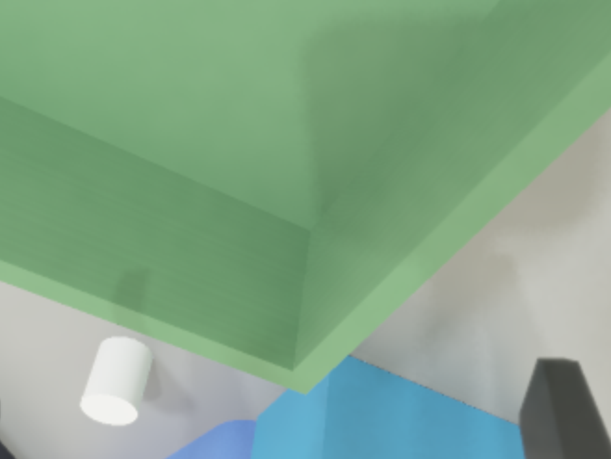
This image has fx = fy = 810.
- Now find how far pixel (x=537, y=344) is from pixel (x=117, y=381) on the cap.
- ~134 mm
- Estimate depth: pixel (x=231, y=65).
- ~184 mm
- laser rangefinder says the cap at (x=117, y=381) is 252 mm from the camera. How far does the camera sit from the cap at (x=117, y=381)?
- 252 mm
